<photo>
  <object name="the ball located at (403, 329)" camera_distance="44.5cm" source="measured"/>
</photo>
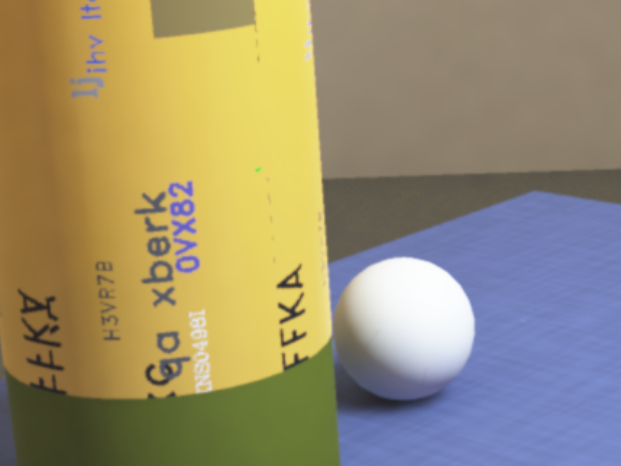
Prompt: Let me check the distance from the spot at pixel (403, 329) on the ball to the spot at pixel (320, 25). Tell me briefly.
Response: 287.1cm

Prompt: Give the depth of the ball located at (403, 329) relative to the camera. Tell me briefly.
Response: That's given as 44.5cm.

